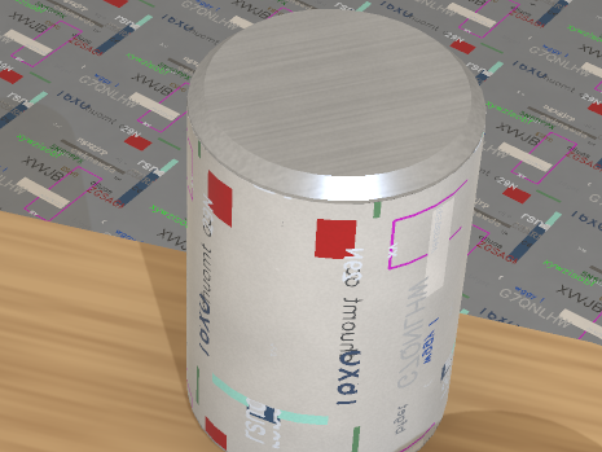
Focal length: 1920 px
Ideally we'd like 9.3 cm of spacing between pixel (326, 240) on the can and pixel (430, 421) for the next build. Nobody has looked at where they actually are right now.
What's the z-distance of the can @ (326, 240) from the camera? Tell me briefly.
The z-distance from the camera to the can @ (326, 240) is 45.6 cm.
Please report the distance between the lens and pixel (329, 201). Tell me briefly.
Measured from the camera, pixel (329, 201) is 44.8 cm away.
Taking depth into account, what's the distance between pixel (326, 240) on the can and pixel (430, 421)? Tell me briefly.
As the crow flies, pixel (326, 240) on the can to pixel (430, 421) is 8.9 cm.
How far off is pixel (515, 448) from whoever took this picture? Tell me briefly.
In camera coordinates, pixel (515, 448) has a depth of 53.4 cm.
